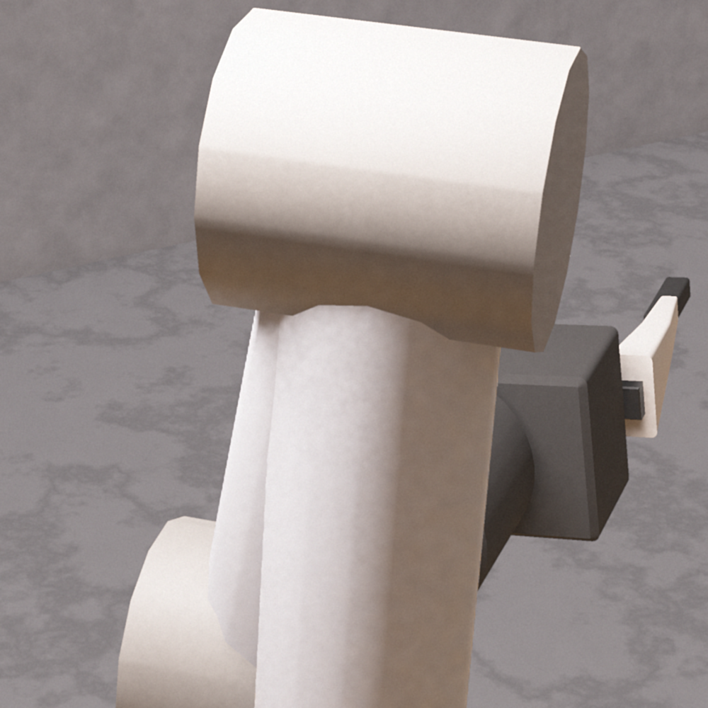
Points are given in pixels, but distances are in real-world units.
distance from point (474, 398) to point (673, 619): 2148 mm.
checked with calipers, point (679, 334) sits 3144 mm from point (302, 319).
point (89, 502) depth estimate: 3033 mm.
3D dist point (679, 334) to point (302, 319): 3144 mm.
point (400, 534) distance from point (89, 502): 2545 mm.
